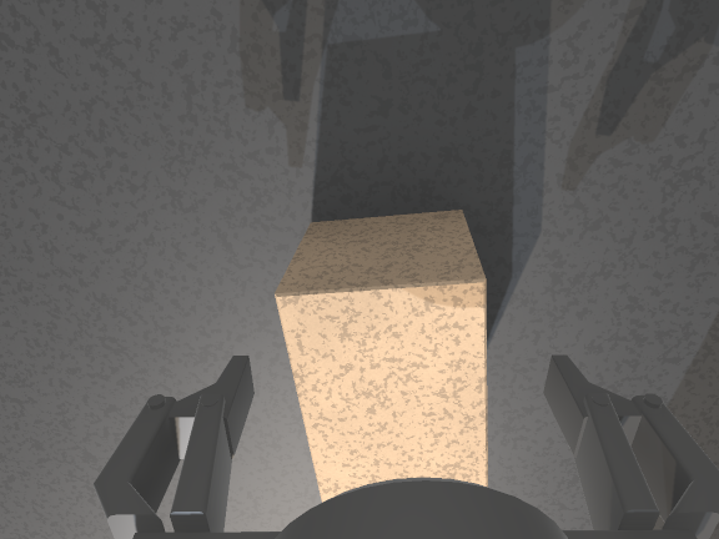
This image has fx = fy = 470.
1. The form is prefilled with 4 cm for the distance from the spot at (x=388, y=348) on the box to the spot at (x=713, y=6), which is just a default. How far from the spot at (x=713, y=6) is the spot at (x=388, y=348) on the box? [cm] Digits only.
15.7
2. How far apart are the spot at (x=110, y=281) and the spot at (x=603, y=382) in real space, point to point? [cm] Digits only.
23.7
